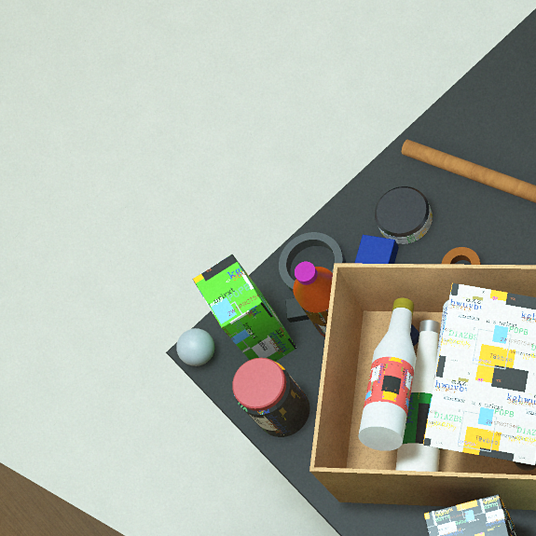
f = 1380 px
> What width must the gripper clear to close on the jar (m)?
0.08 metres
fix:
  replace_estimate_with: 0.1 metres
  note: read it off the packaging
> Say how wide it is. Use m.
0.1 metres
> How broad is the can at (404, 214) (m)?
0.11 metres
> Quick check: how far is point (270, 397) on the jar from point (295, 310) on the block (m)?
0.27 metres
